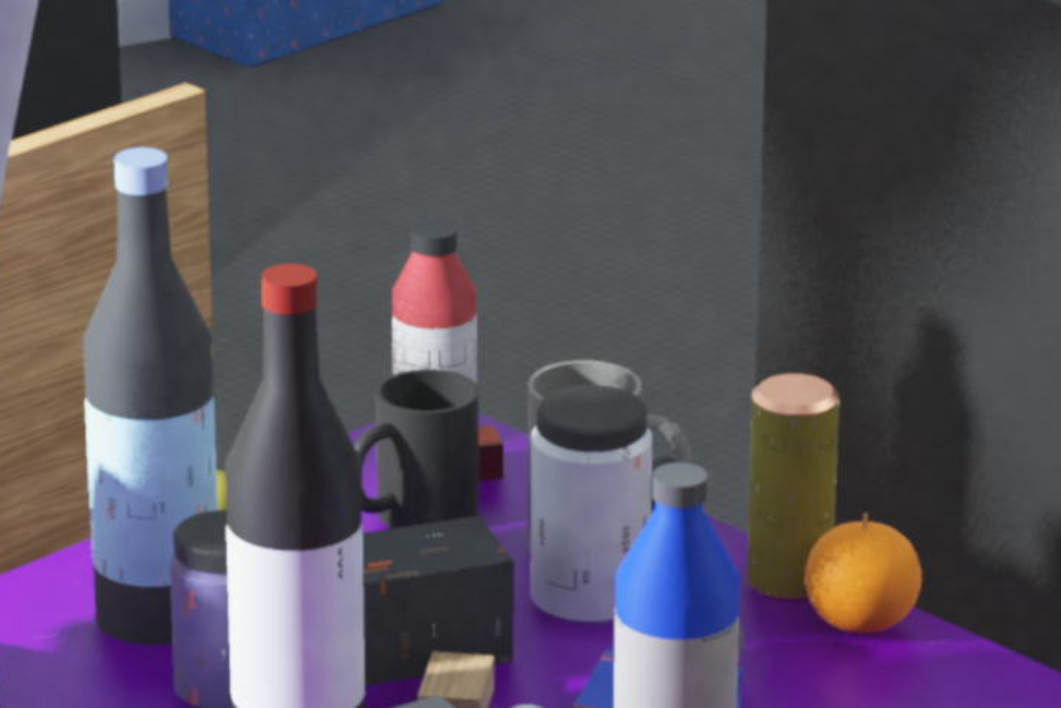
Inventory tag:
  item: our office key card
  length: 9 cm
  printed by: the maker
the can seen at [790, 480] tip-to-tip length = 14 cm.
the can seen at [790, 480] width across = 5 cm.
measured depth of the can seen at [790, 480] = 280 cm.
